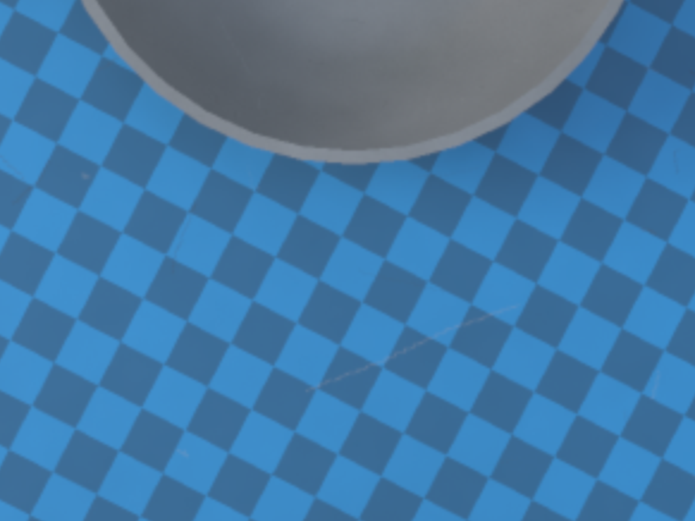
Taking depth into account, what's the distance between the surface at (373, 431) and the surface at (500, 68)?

Somewhere around 100 millimeters.

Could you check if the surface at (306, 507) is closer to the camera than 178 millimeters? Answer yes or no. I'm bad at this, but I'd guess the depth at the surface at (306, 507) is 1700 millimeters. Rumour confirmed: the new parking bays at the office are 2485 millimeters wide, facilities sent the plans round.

No

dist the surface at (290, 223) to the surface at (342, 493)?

About 73 millimeters apart.

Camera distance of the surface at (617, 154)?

The surface at (617, 154) sits about 265 millimeters away.

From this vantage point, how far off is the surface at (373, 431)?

About 269 millimeters from the camera.

